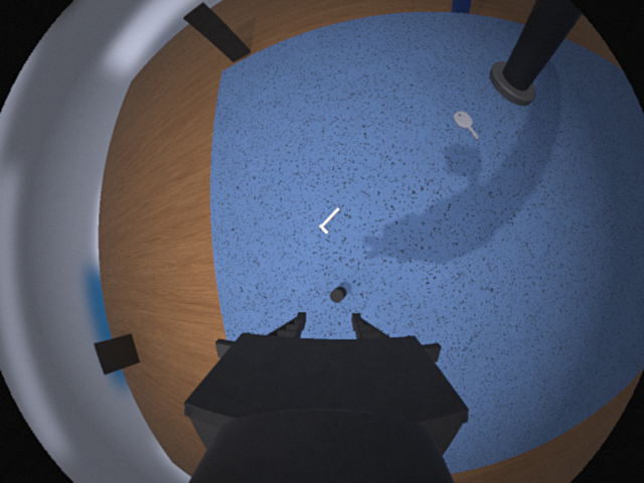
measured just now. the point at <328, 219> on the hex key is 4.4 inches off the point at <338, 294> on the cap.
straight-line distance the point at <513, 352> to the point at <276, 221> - 18.8 inches
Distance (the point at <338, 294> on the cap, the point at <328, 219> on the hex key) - 4.4 inches
